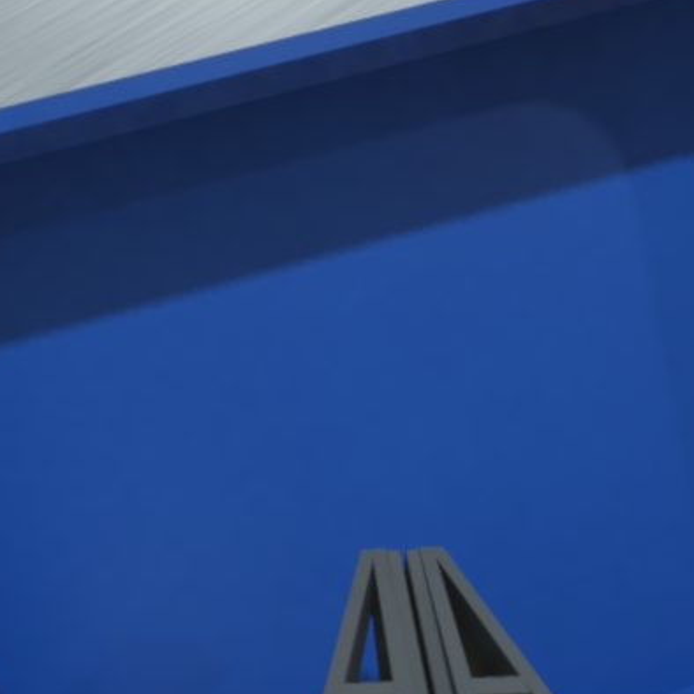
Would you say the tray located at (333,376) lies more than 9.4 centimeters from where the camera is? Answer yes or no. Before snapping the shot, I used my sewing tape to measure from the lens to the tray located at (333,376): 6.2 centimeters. no
